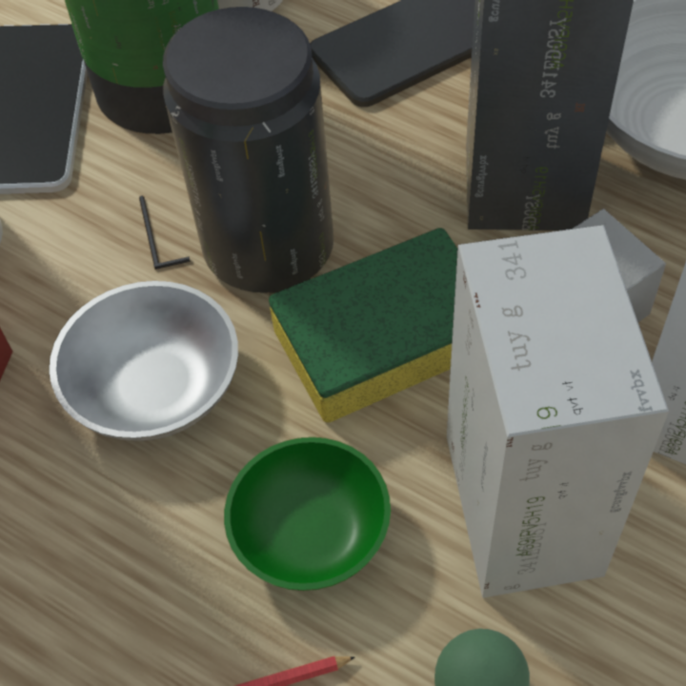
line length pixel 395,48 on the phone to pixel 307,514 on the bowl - 338 millimeters
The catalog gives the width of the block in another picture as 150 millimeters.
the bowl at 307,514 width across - 80 millimeters
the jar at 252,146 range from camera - 536 millimeters
